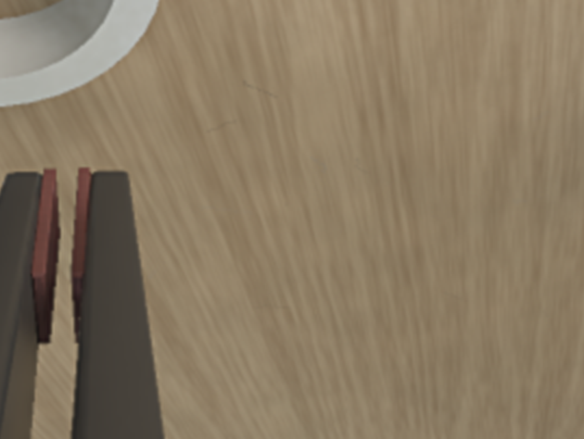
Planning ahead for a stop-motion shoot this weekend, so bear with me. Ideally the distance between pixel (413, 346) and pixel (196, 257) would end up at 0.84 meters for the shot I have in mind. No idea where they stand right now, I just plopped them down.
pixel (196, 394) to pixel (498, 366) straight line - 0.15 meters
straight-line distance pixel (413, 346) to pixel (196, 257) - 0.137 meters
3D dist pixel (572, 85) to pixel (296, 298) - 0.153 meters
